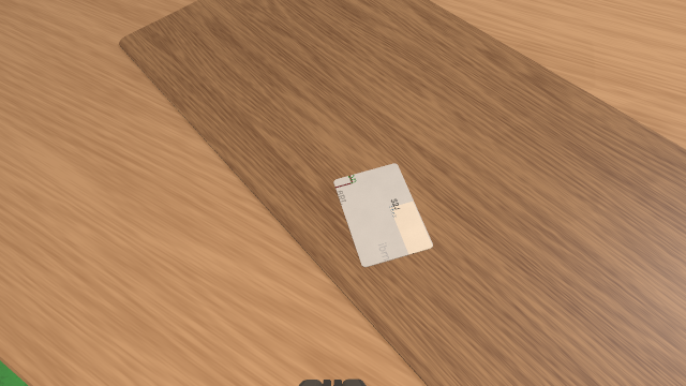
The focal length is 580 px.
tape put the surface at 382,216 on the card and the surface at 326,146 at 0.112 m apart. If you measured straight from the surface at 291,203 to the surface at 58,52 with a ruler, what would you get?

0.441 m

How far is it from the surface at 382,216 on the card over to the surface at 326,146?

0.112 m

